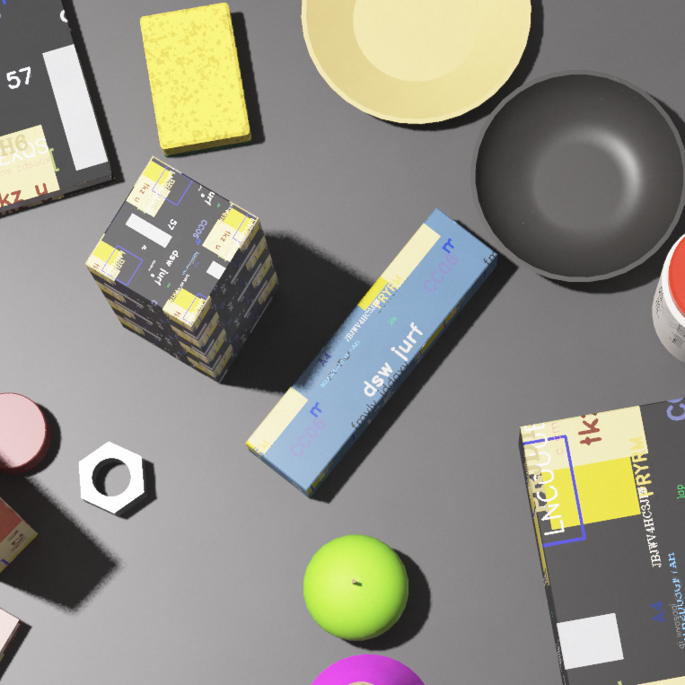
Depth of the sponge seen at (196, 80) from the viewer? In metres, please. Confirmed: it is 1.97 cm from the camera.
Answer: 1.97 cm can't be right. It looks like about 1.97 m.
